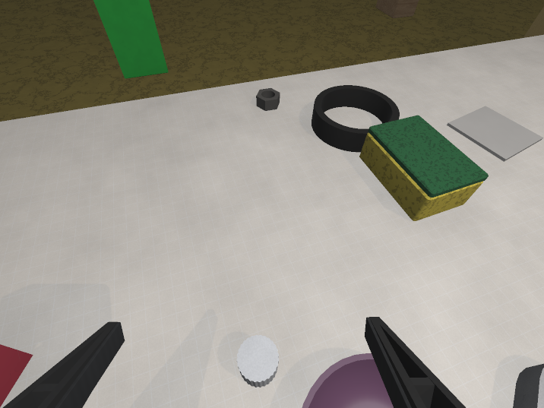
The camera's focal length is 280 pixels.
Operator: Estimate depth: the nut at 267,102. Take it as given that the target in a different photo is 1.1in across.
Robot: 13.1in.
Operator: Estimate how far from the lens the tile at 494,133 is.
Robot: 12.5in.
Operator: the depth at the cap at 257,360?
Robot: 6.1in.
